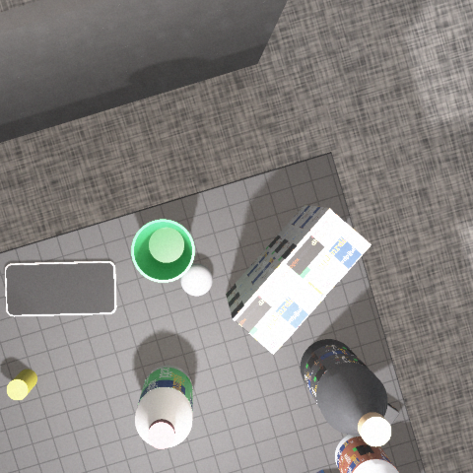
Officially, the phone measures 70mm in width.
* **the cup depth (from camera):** 1101mm
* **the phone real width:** 70mm
